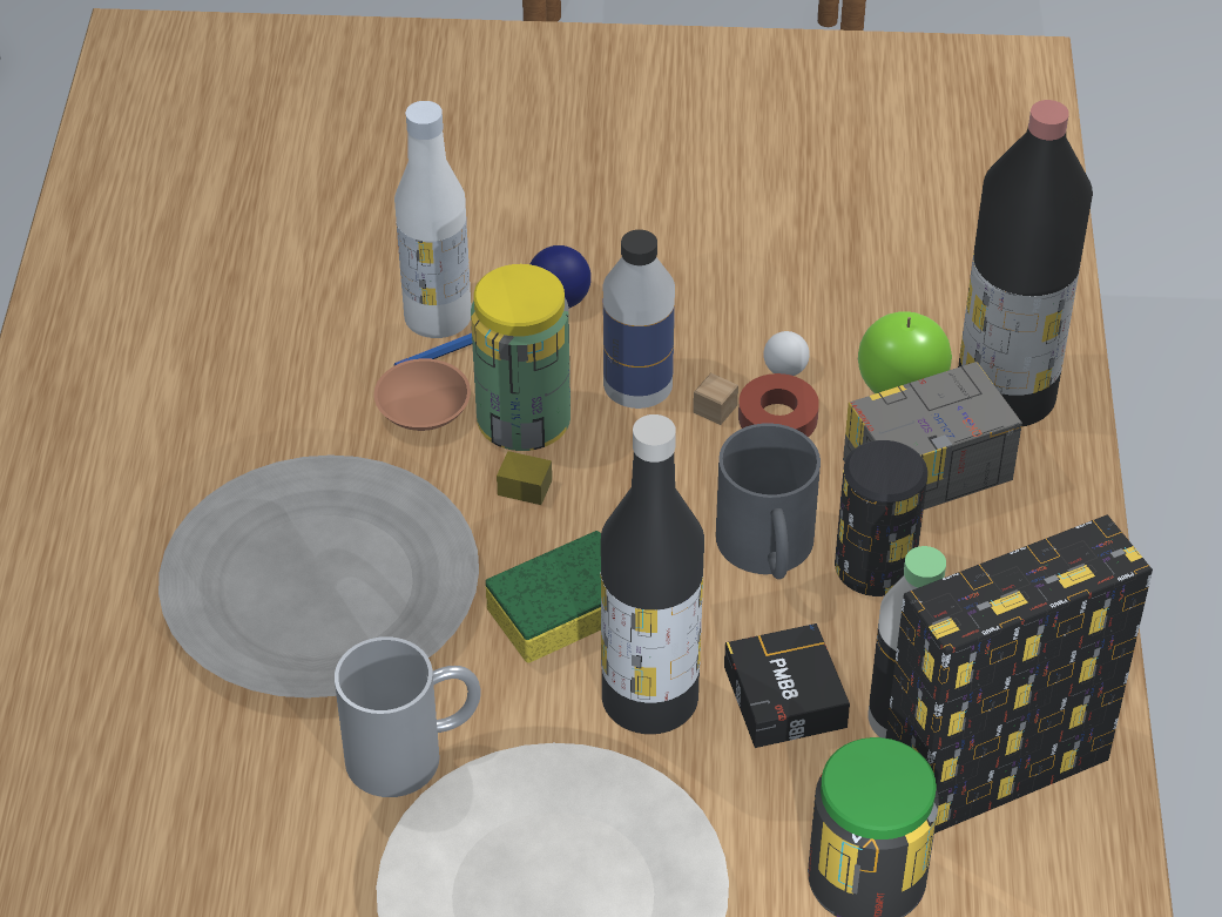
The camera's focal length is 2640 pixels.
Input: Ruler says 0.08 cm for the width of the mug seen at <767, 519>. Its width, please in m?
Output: 0.08 cm can't be right. It looks like about 0.08 m.
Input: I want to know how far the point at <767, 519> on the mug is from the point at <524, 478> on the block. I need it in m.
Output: 0.22 m.
